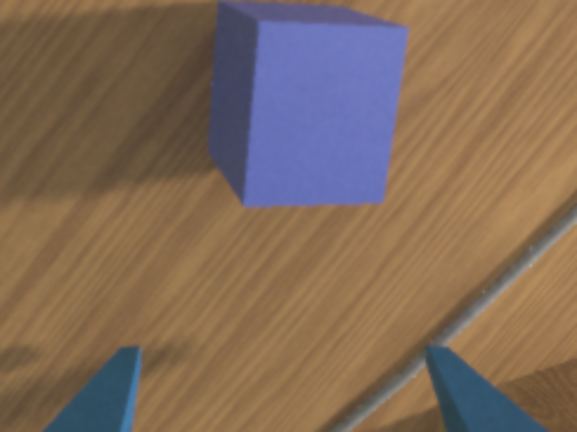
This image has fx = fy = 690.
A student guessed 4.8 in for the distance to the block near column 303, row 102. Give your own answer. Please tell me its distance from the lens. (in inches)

Approximately 4.3 in.

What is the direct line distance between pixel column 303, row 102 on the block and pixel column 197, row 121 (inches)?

Approximately 1.3 in.

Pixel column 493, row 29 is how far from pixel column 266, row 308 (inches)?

Approximately 3.1 in.

